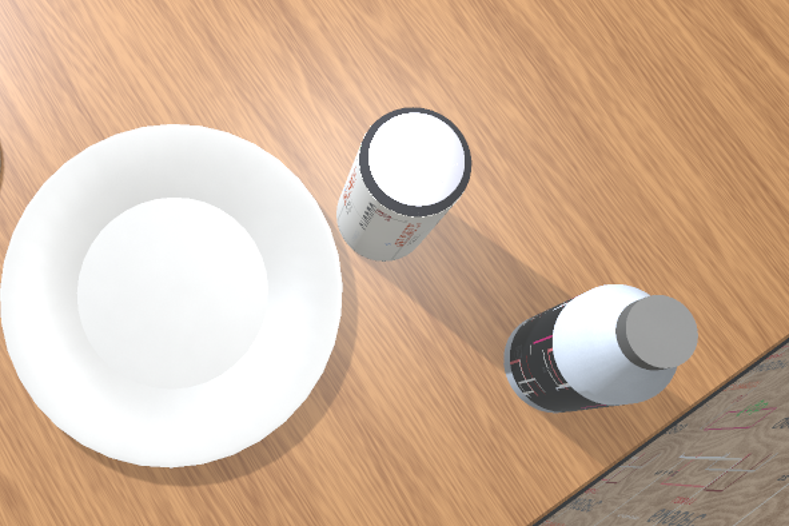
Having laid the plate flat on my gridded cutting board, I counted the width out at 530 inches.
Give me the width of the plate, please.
I think there's been a mix-up: it looks like 7.4 inches, not 530 inches.
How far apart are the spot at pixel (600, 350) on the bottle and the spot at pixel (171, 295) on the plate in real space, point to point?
9.6 inches
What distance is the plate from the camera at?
24.7 inches
